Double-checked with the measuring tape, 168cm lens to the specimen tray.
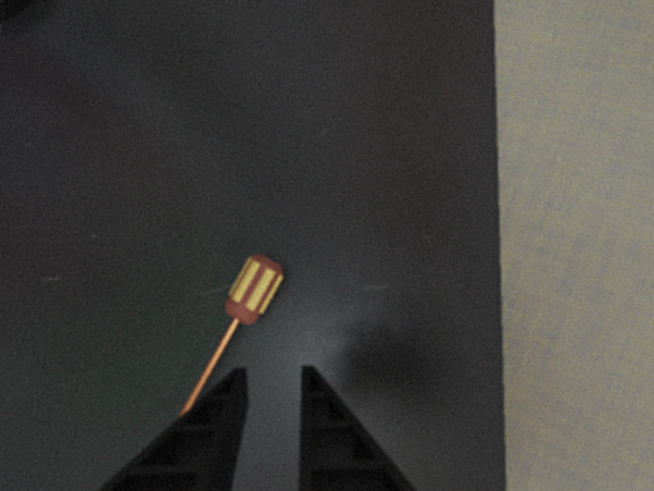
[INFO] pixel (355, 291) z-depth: 29cm
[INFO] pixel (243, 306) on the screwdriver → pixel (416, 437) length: 12cm
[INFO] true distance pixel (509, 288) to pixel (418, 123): 11cm
